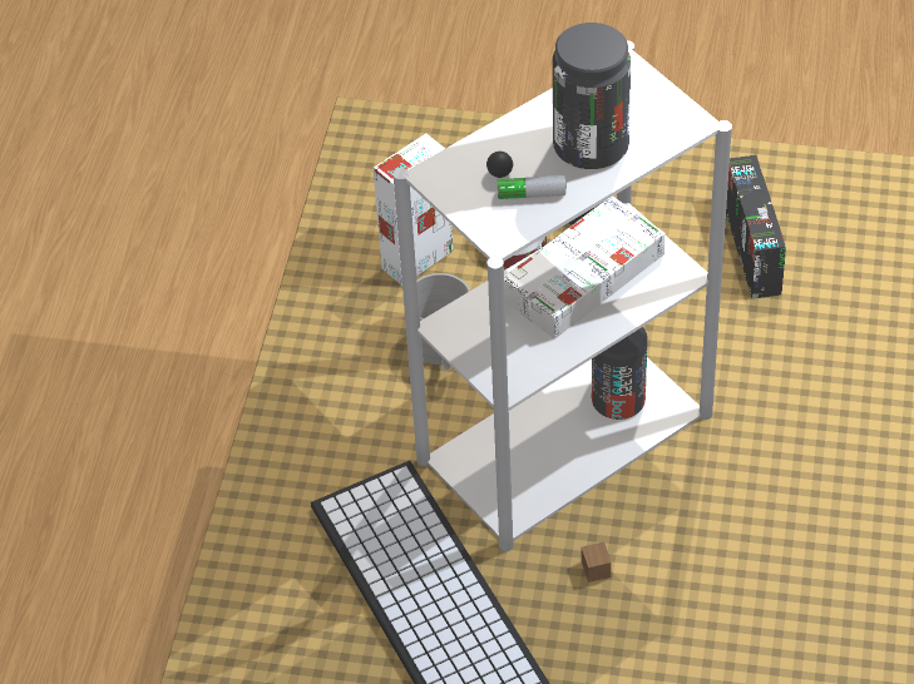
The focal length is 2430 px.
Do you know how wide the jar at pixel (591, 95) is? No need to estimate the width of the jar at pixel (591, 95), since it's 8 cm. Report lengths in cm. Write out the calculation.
True span ≈ 8.0 cm (your figure)
So the width is 8.0 cm.
